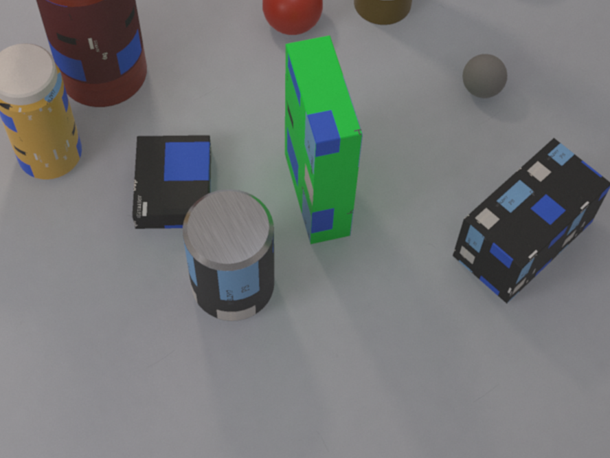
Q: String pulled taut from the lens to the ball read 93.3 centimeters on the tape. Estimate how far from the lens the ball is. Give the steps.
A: Distance = 93.3 cm (as stated)
So the depth is 93.3 cm.
